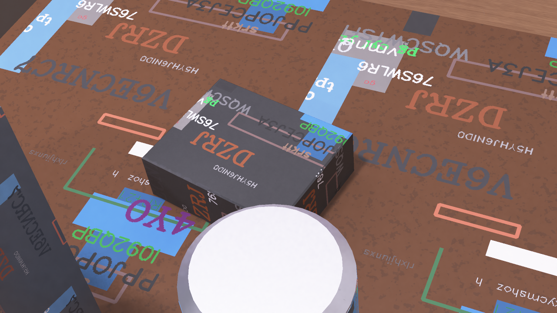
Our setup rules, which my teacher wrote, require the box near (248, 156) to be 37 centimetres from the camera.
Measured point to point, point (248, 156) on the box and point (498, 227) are 12.7 centimetres apart.
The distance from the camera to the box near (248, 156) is 40.8 centimetres.
